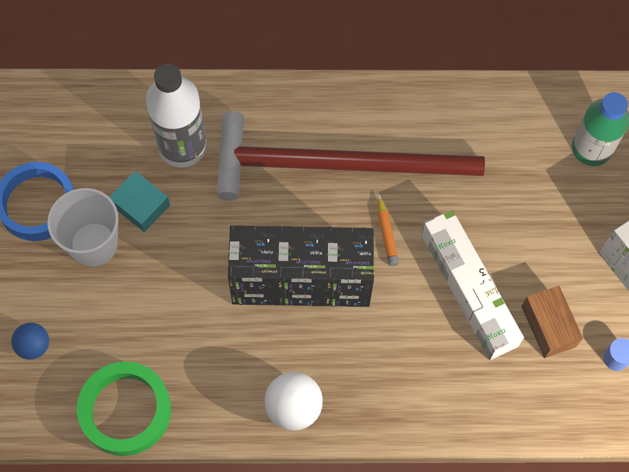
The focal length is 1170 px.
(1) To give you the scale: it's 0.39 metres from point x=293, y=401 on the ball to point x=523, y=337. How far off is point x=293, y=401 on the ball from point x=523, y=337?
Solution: 0.39 metres
